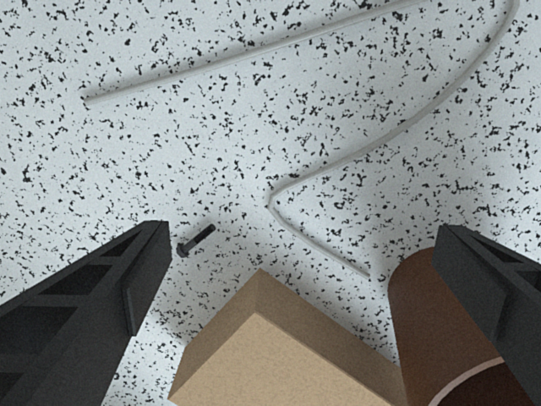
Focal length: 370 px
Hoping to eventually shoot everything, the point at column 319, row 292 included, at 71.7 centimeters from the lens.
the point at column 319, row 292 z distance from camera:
24.9 centimeters
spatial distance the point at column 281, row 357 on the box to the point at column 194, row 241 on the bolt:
8.5 centimeters
